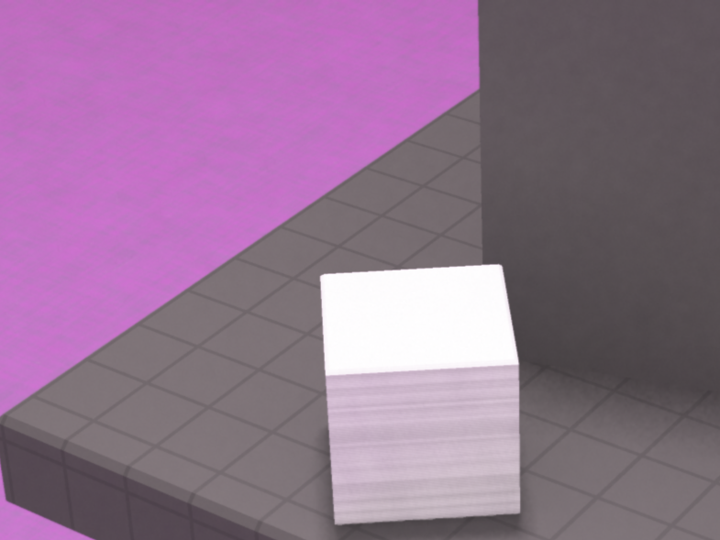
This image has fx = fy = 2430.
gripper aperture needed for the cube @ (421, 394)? Width-wise, the cube @ (421, 394) comes in at 0.045 meters.
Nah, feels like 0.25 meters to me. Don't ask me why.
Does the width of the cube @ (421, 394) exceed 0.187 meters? no
